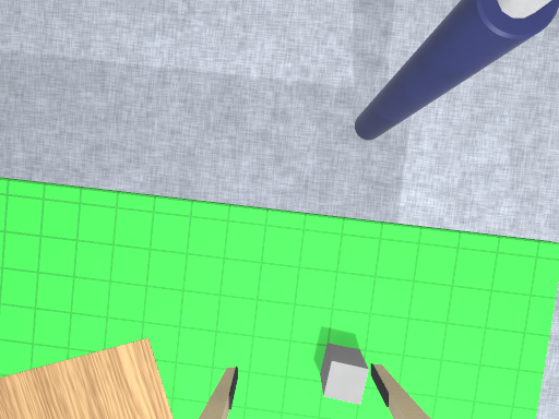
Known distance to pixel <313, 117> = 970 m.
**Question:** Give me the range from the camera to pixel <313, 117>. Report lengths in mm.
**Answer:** I think there's been a mix-up: it looks like 971 millimeters, not 970 m.

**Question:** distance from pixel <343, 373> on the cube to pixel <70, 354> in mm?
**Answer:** roughly 341 millimeters

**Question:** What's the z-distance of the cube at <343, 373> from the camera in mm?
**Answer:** roughly 338 millimeters

